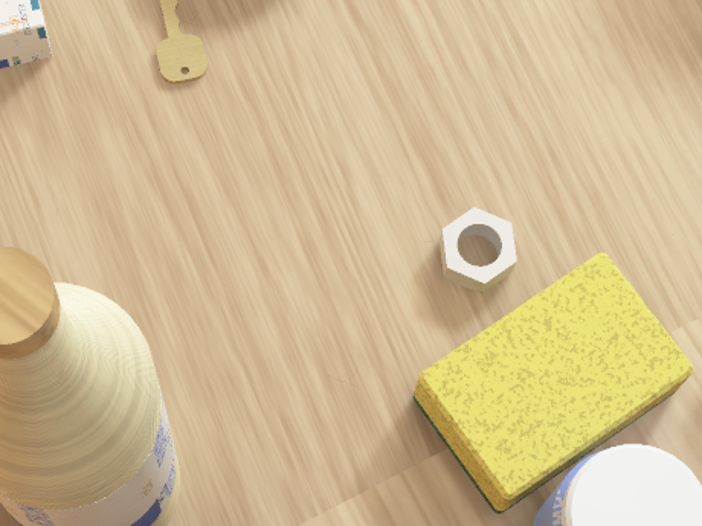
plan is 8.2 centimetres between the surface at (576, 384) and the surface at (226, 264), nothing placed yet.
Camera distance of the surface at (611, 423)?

80.3 centimetres

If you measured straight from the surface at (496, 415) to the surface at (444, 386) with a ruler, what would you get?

2.5 centimetres

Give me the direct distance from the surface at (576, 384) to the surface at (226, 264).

17.2 centimetres

